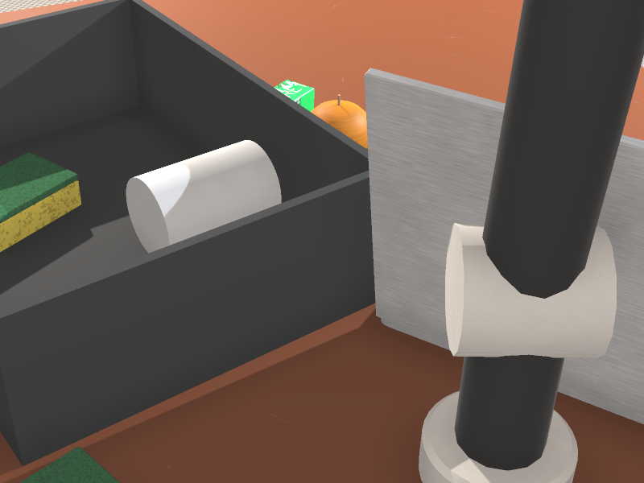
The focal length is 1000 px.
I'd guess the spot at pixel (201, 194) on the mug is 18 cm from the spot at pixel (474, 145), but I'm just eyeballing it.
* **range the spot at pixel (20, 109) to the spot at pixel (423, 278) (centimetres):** 46.7
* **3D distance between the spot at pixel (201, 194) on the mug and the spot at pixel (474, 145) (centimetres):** 25.5
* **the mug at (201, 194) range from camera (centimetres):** 77.1
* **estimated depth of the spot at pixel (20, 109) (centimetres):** 95.7
